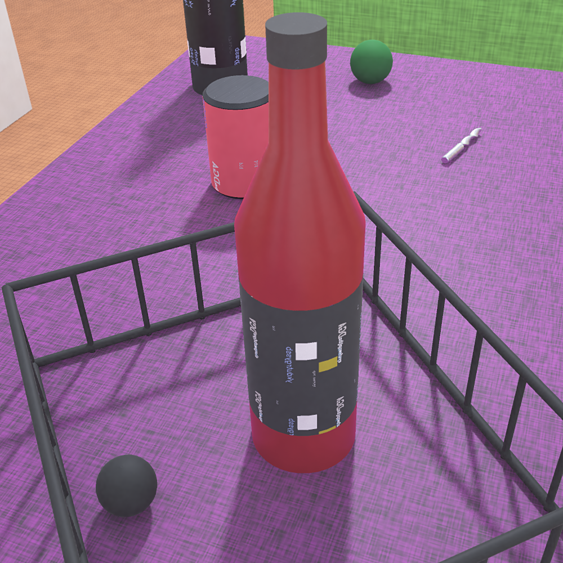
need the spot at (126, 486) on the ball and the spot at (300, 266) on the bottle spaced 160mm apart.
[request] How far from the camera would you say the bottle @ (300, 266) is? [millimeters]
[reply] 408mm from the camera.
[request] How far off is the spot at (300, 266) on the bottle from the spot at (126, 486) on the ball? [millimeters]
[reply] My estimate is 188mm.
